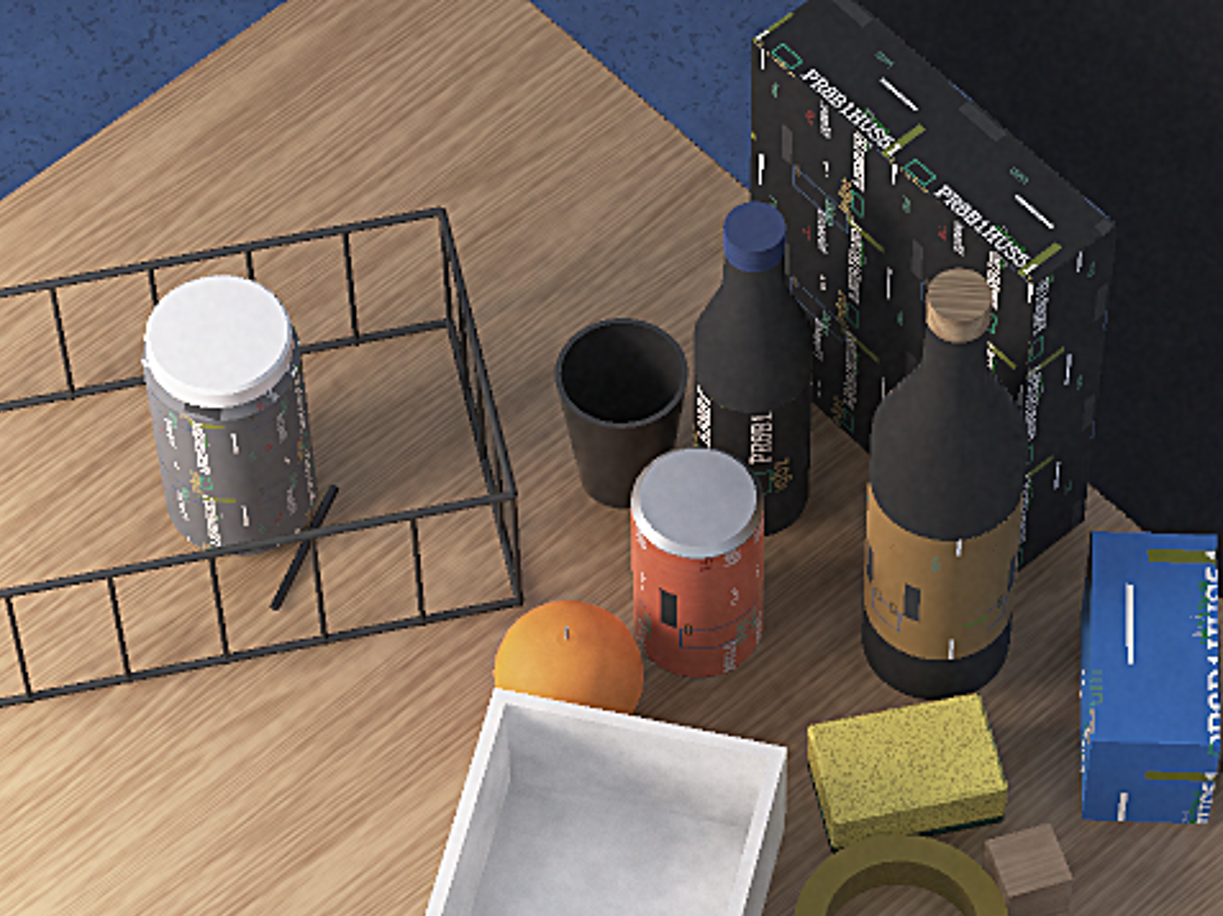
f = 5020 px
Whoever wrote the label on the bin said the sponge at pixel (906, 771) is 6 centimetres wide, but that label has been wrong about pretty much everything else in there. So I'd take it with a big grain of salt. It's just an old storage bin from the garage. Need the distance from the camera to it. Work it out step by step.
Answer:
Actual size ≈ 6.4 cm
Edge pixels: (894, 708), (919, 834)
Size in pixels = sqrt((919 - 894)^2 + (834 - 708)^2) = 128 px
Depth = focal length * actual size / size in pixels = 5020 * 6.4 / 128 = 251.0 cm
